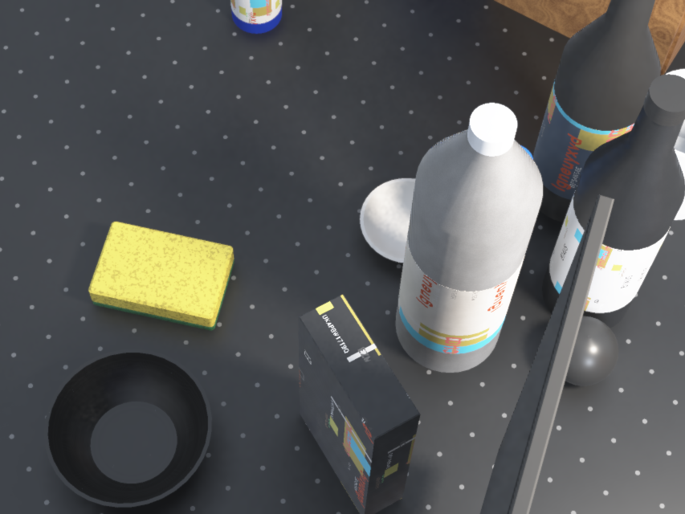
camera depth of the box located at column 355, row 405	88.5cm.
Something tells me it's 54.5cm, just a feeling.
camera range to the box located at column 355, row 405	88.5cm.
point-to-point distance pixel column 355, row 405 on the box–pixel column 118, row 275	30.6cm.
